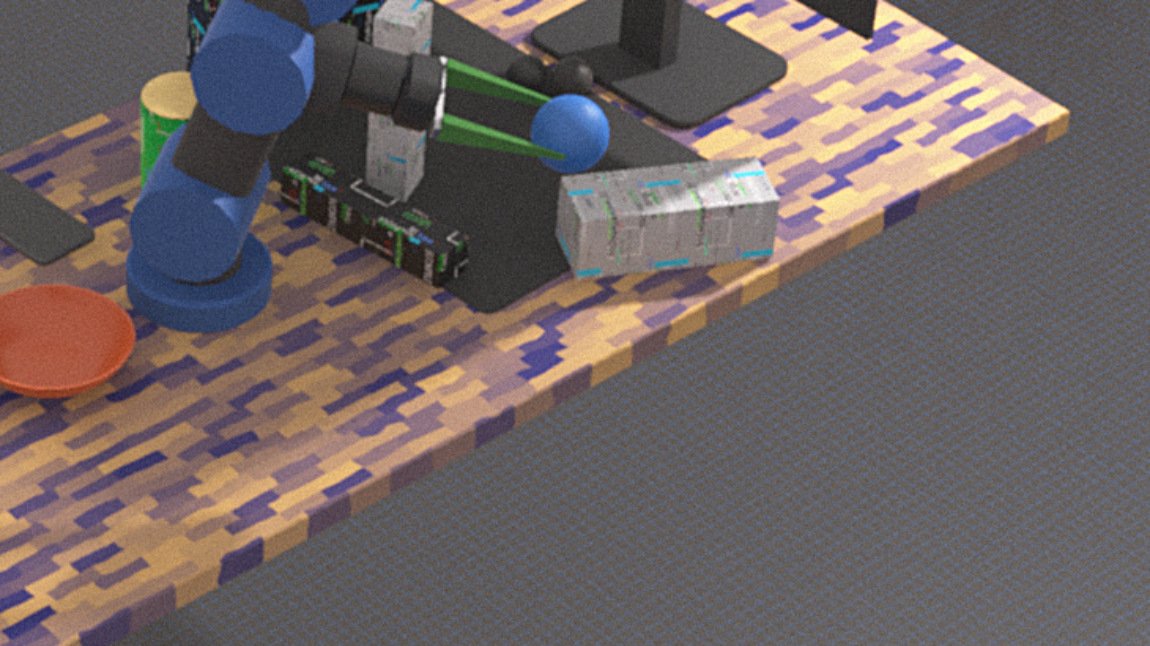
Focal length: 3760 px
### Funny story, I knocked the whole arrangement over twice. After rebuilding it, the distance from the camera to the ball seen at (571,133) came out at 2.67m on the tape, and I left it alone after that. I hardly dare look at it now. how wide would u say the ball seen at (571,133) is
Approximately 0.05m

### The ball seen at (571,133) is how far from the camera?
2.67m

